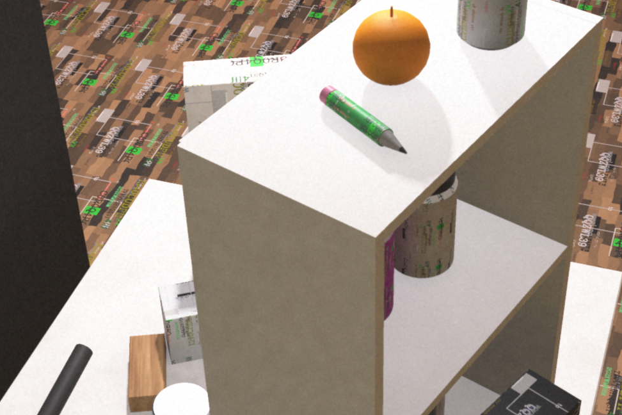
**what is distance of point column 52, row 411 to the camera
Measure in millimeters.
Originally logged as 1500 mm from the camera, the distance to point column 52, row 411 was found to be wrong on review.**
Approximately 1413 mm.

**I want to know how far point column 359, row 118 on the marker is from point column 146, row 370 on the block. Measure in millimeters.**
Approximately 633 mm.

